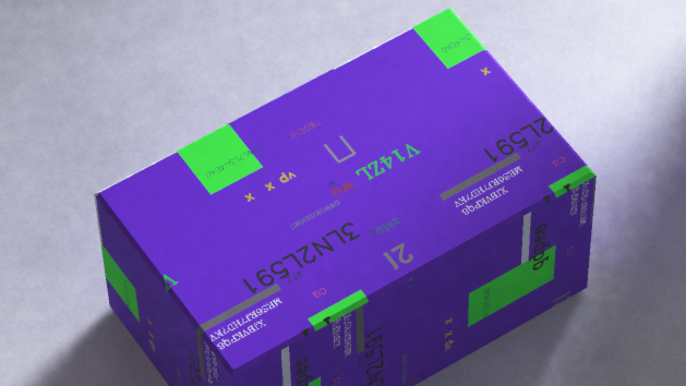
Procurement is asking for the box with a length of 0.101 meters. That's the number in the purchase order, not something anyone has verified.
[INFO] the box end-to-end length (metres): 0.09
